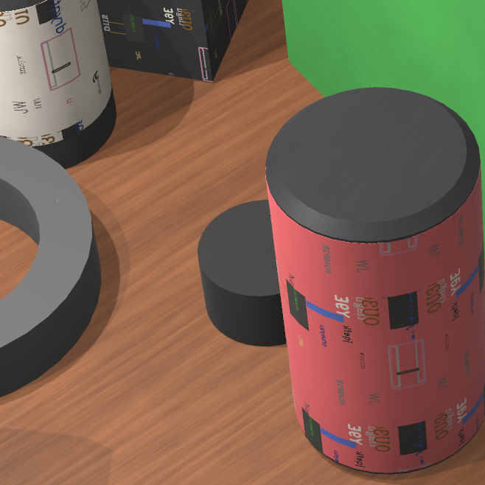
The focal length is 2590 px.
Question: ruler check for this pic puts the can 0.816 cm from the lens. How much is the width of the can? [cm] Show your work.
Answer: 0.816 cm can't be right, so I'll go by the picture.
Depth ≈ 81.6 cm
Edge pixels: (280, 289), (484, 272)
Size in the image = sqrt((484 - 280)^2 + (289 - 272)^2) = 205 px
Actual size = depth * size in the image / focal length = 81.6 * 205 / 2590 = 6.5 cm
